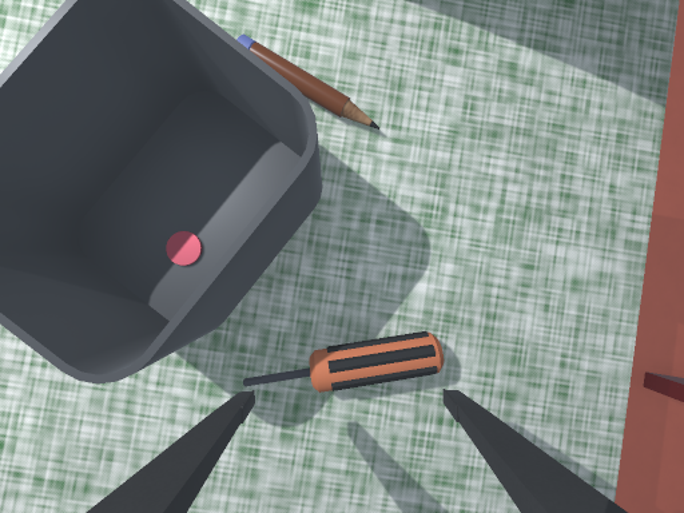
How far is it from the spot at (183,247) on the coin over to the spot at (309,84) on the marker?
11.5 cm.
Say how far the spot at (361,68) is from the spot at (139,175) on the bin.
14.3 cm.
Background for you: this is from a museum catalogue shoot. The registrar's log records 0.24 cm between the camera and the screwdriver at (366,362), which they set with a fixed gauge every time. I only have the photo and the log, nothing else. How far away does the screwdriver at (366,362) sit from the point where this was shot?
Roughly 15.9 cm. The 0.24 cm figure must have the wrong number or unit.
